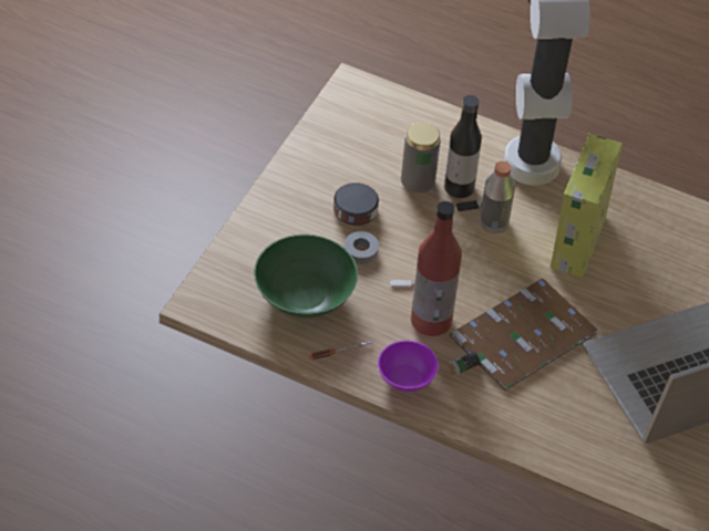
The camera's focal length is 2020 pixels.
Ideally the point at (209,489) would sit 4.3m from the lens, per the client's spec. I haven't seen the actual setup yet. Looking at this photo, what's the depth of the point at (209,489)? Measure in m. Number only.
4.2

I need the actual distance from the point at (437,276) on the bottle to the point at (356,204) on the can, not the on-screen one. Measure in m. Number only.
0.3

